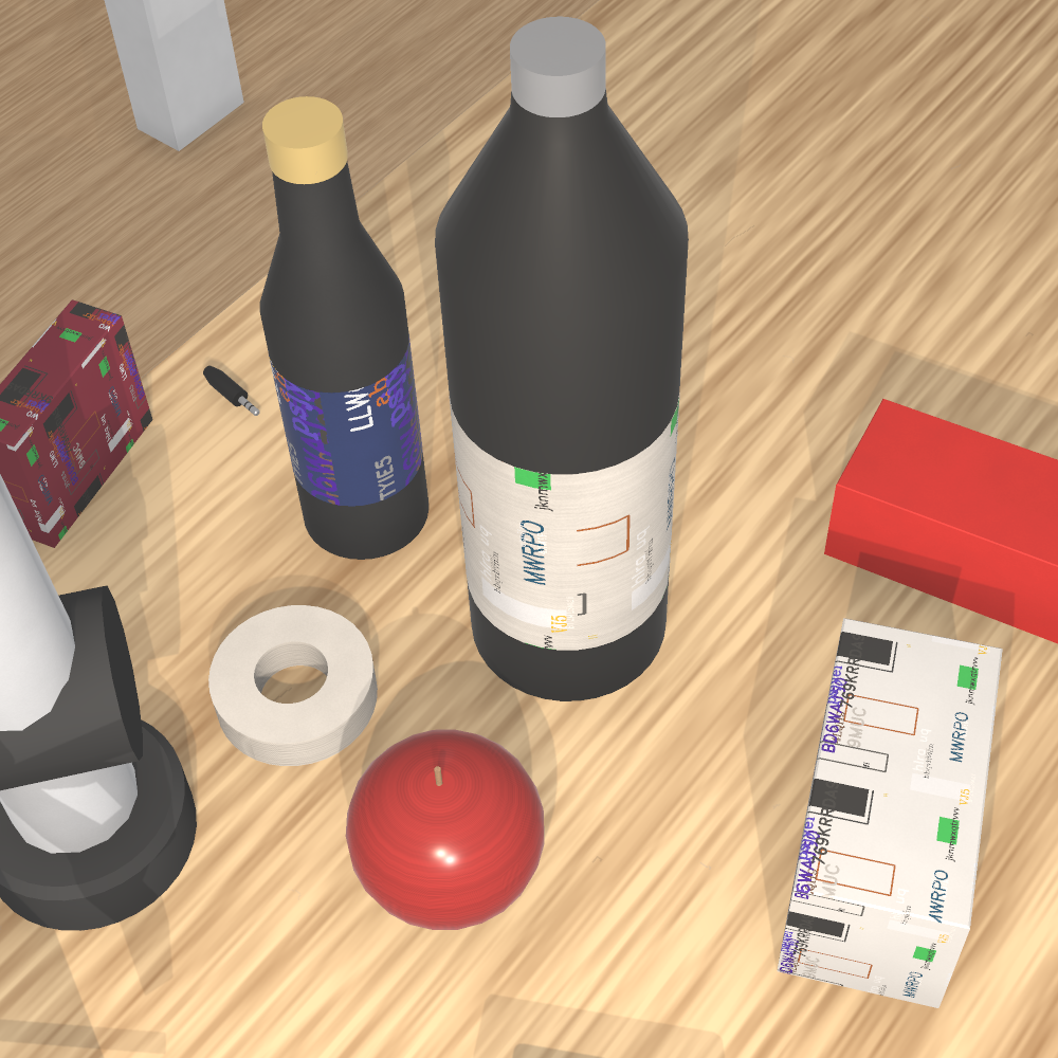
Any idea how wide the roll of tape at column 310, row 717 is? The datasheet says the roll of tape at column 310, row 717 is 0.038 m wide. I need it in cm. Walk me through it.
True size = 3.8 cm, as given
So the width is 3.8 cm.
